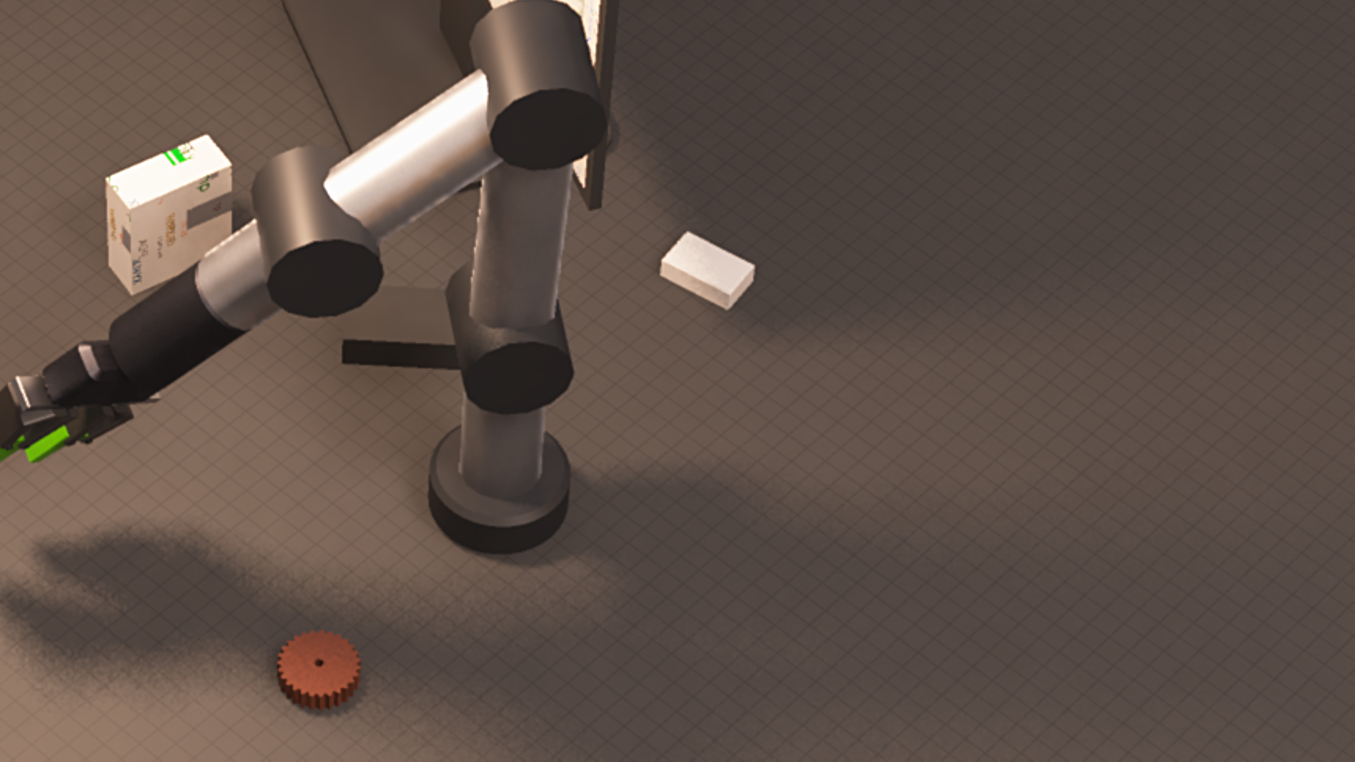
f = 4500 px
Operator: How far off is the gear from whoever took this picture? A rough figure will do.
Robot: ~2.6 m
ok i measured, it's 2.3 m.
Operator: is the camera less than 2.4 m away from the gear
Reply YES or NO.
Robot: YES
